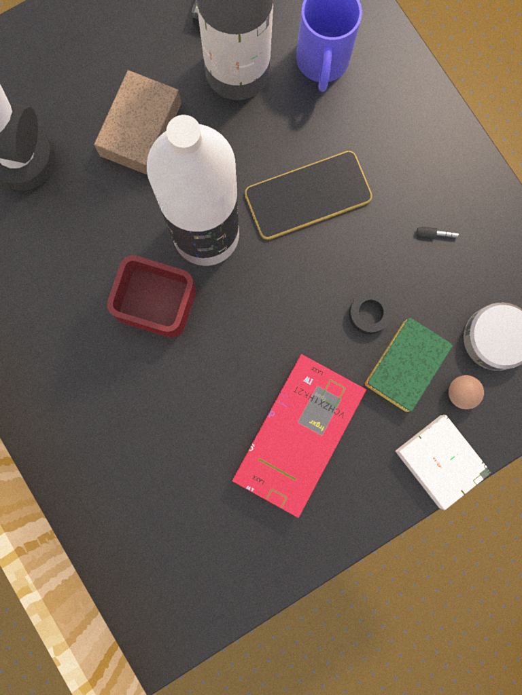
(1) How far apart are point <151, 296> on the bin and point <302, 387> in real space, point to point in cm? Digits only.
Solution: 23.1
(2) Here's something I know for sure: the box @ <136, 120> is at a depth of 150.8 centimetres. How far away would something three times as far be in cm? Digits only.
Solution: 452.4
